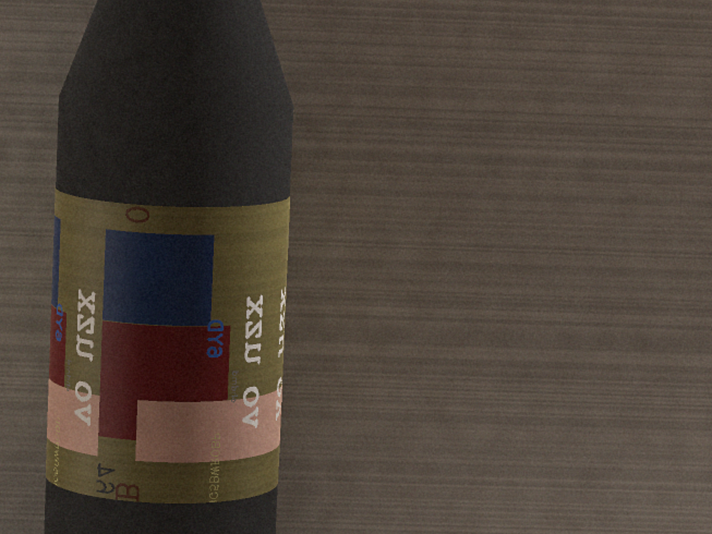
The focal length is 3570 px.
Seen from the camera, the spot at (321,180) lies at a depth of 96 centimeters.
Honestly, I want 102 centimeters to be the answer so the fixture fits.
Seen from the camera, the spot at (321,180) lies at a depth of 96 centimeters.
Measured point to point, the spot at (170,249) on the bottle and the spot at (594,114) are 14 centimeters apart.
